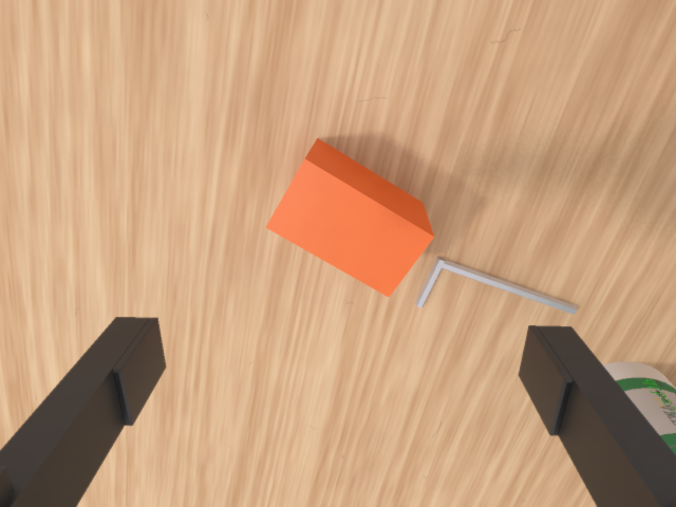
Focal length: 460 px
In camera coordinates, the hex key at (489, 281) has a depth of 25.9 centimeters.
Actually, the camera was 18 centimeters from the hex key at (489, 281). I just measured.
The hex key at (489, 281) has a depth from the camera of 18 centimeters.
